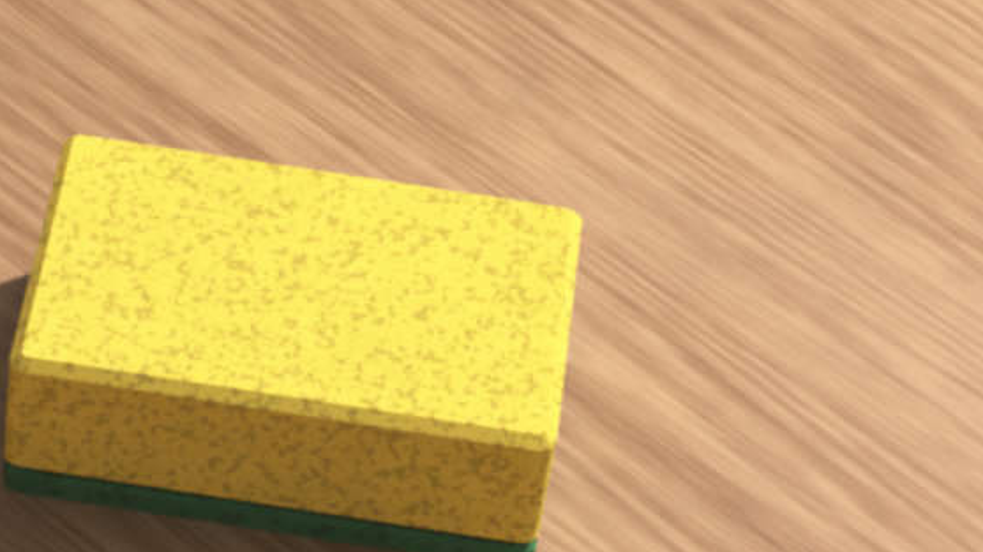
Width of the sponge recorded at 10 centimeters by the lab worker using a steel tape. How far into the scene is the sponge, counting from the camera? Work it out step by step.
True span ≈ 10.0 cm (as stated)
Edges: (21, 309), (560, 391)
Span in pixels = √((560 - 21)² + (391 - 309)²) = 545 px
Focal length ≈ 4290 px
Distance from the camera = focal length · true span / span in pixels = 4290 · 10.0 / 545 = 78.7 cm
